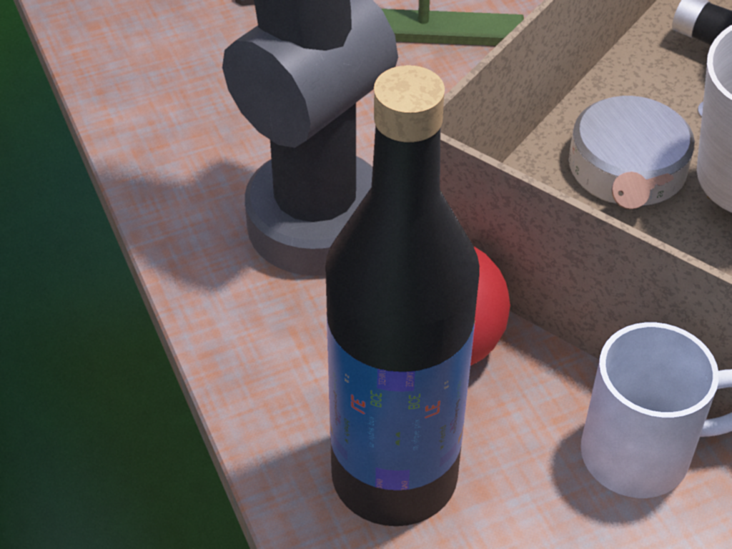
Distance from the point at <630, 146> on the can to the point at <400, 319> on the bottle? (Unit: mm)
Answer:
~358 millimetres
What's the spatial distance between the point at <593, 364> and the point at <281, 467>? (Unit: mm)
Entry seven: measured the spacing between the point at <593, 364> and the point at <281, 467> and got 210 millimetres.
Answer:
210 millimetres
